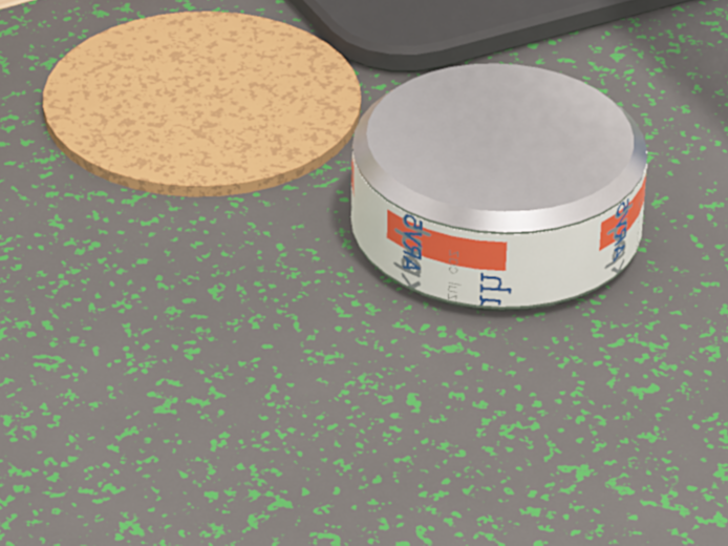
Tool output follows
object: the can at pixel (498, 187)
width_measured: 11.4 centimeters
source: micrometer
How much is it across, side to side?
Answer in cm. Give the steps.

Real size ≈ 11.4 cm (from the question)
There's nothing to calculate: the width is 11.4 cm.
